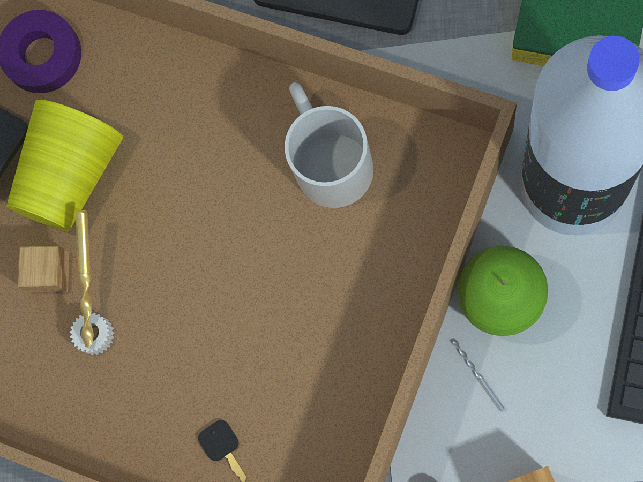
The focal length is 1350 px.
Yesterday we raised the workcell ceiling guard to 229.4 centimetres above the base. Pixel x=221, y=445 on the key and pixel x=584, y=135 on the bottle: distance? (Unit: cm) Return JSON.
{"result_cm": 41.4}
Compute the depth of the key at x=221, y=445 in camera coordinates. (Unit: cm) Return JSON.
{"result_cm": 110}
